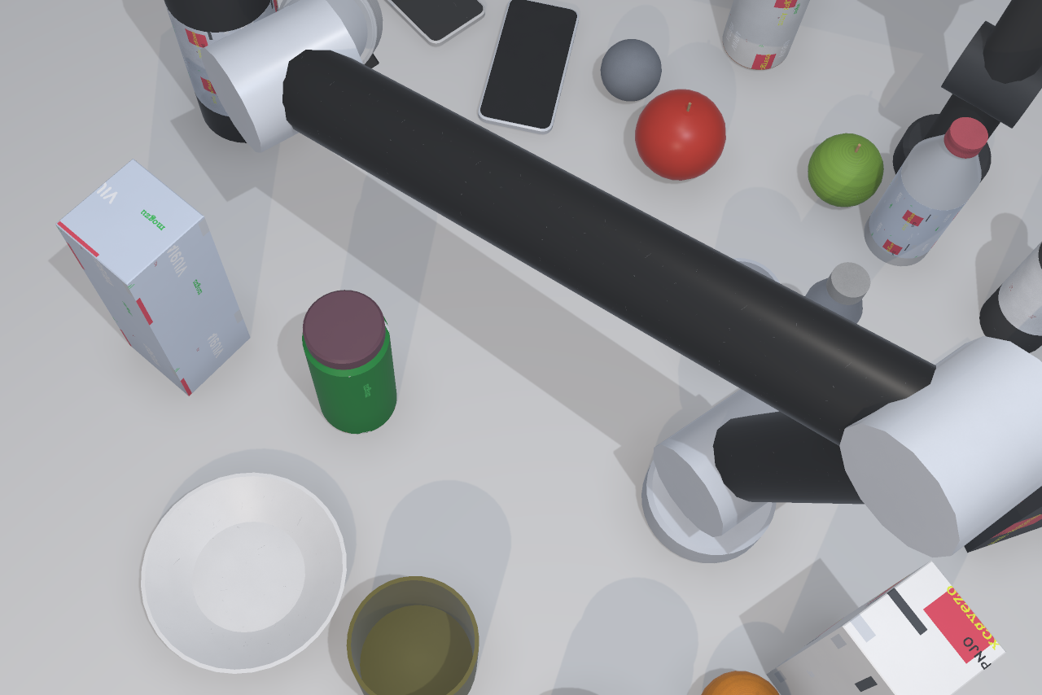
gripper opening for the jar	6cm
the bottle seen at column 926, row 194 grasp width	6cm
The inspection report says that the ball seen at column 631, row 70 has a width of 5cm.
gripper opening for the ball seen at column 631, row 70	5cm
